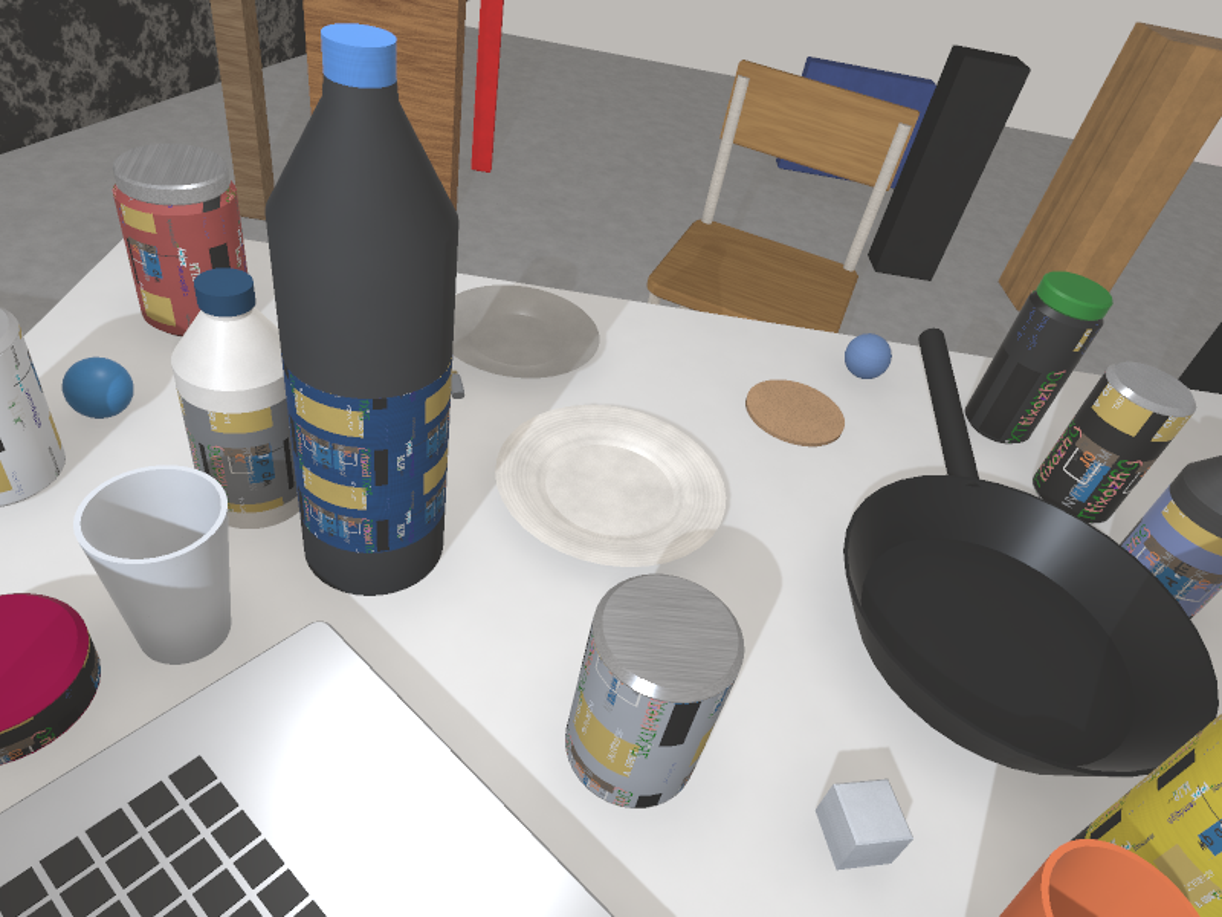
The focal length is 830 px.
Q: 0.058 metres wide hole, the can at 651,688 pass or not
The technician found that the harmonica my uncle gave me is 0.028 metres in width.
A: No
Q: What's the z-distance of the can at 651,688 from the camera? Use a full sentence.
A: The distance between the lens and the can at 651,688 is 0.37 metres.
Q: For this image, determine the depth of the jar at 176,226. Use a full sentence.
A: The scene depth at the jar at 176,226 is 0.605 metres.
